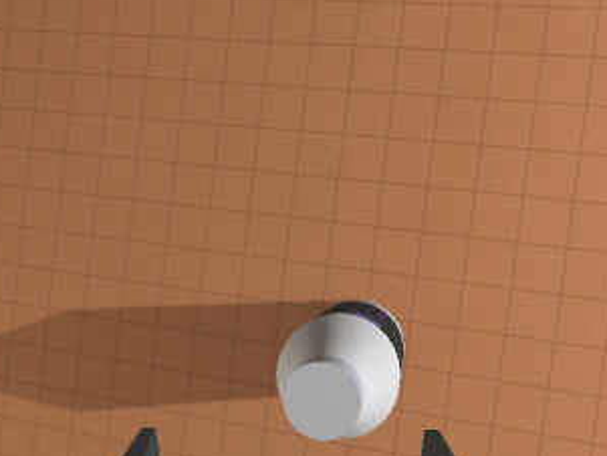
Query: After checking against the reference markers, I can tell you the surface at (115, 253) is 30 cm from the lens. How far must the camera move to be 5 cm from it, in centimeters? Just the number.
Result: 25
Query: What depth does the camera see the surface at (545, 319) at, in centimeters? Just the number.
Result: 25.8
